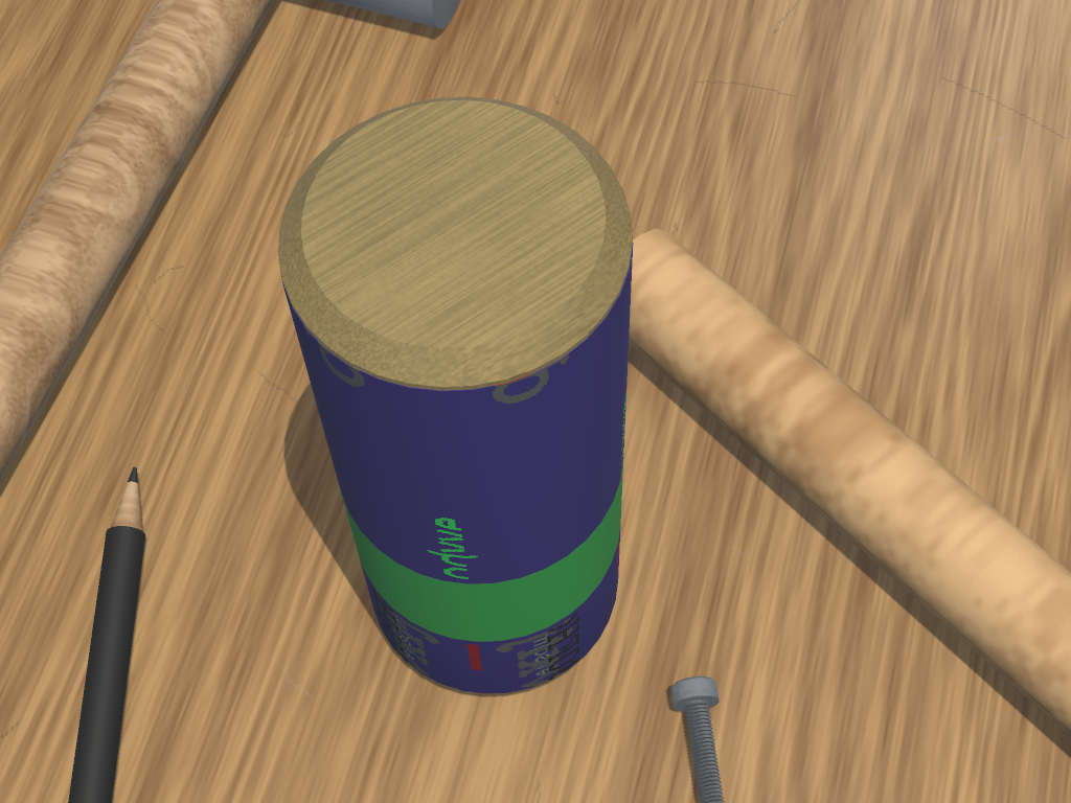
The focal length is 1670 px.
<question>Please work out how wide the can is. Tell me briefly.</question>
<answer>52 mm, roughly.</answer>
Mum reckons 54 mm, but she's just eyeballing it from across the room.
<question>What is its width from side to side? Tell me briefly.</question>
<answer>Approximately 52 mm.</answer>
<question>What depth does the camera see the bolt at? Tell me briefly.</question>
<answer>338 mm or so.</answer>
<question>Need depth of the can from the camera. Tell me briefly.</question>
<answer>236 mm or so.</answer>
